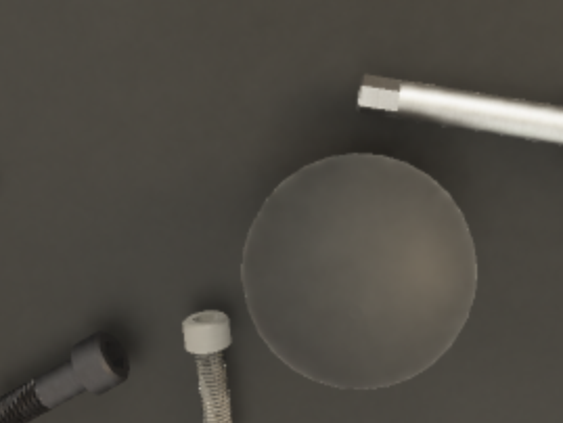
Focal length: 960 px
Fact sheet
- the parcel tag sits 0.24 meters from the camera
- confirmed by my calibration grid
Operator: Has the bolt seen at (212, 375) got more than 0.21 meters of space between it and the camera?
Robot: yes
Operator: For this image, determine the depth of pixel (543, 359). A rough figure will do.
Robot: 0.26 meters
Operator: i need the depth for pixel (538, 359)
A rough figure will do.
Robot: 0.26 meters
